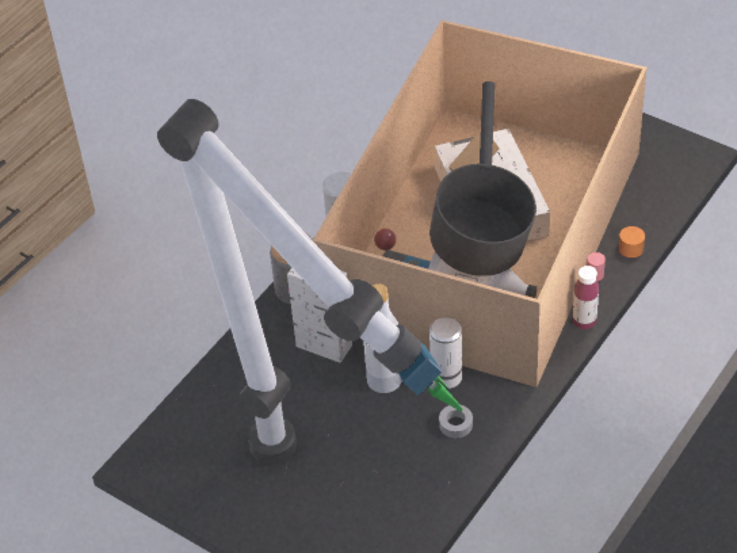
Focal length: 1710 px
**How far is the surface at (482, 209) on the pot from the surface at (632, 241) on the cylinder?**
0.3 m

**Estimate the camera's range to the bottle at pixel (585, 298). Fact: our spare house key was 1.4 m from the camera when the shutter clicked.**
2.92 m

